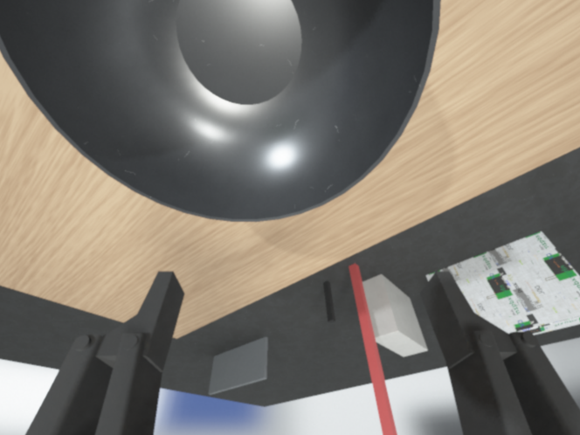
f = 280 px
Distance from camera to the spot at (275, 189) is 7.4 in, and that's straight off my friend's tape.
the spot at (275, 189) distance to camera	7.4 in.
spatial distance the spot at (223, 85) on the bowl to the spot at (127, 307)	13.8 in.
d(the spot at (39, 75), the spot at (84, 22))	1.3 in.
